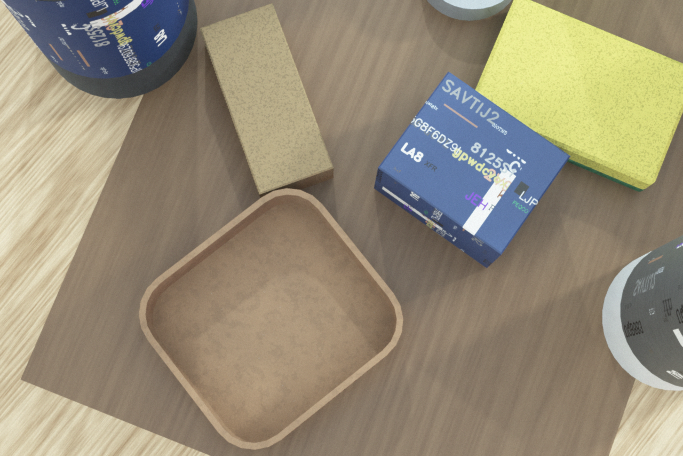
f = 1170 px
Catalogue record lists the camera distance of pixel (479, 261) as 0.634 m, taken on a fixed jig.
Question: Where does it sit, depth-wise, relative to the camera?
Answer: 0.634 m

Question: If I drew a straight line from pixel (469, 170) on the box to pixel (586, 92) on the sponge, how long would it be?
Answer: around 0.09 m

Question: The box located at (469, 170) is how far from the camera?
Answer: around 0.588 m

